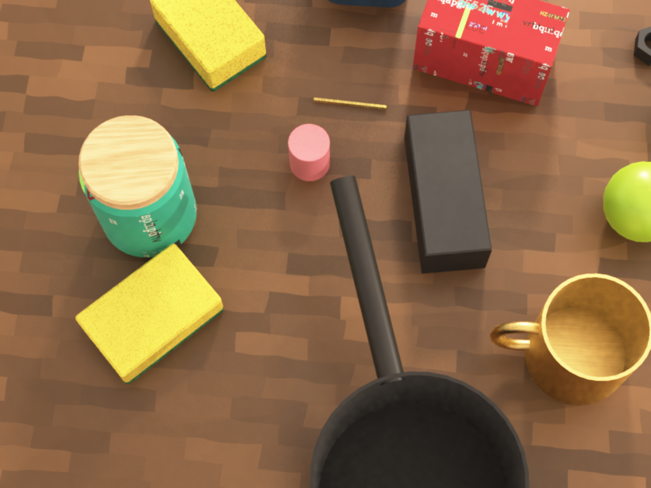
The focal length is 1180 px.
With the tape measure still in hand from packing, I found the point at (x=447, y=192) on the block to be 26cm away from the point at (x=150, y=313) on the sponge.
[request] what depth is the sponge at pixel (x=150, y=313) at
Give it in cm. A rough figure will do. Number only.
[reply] 95
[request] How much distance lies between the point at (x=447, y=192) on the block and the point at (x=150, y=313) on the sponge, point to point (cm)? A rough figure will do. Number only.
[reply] 26
